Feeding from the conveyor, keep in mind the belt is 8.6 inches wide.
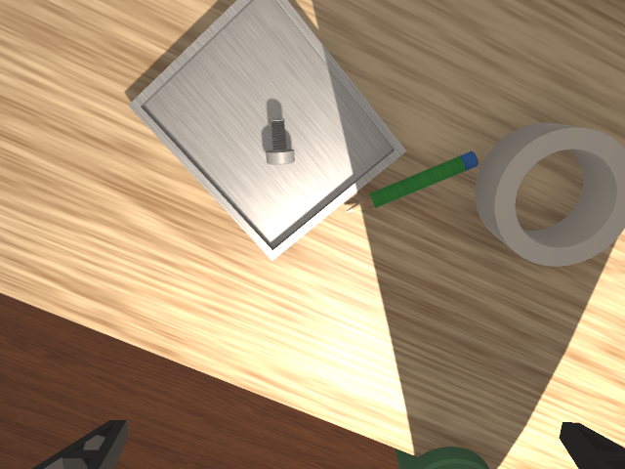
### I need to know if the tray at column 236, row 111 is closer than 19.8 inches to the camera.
Yep.

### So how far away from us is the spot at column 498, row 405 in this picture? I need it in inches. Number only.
18.9

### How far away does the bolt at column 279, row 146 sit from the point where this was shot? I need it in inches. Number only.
15.4

